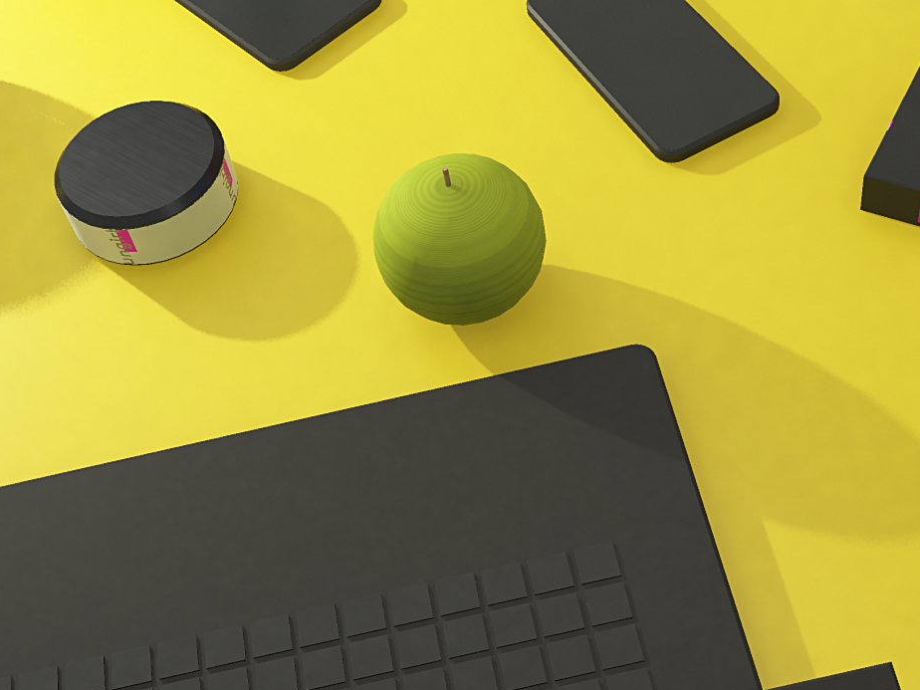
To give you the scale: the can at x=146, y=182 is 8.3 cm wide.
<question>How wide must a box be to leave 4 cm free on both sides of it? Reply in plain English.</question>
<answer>Going by the figure you gave, it's 16.3 cm.</answer>
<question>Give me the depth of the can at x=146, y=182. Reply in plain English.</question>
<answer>In camera coordinates, the can at x=146, y=182 has a depth of 76.5 cm.</answer>
